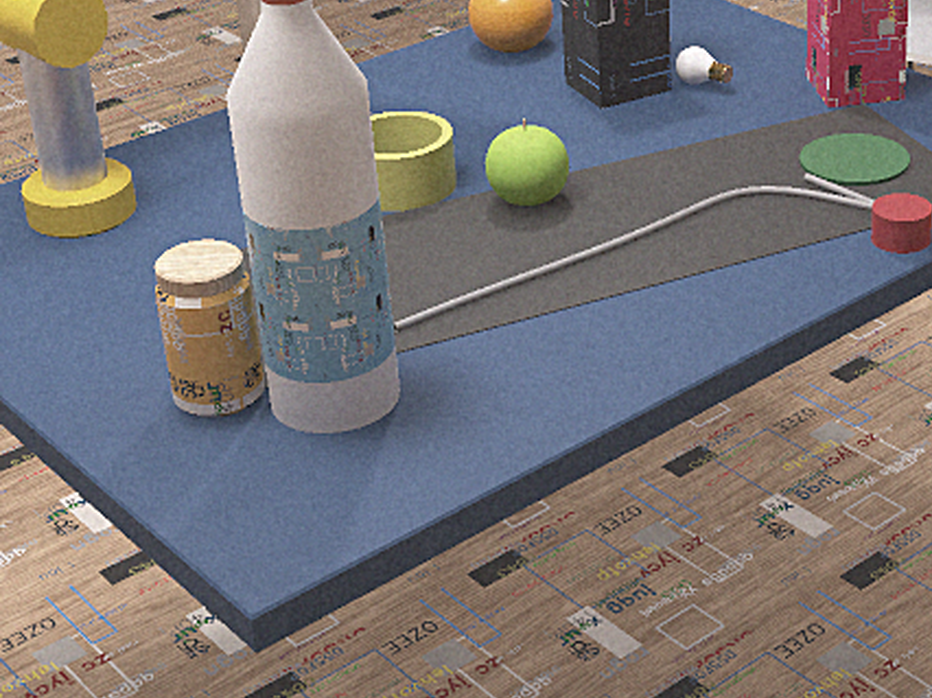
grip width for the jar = 0.06 metres
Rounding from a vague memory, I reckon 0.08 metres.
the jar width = 0.06 metres
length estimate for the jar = 0.12 metres
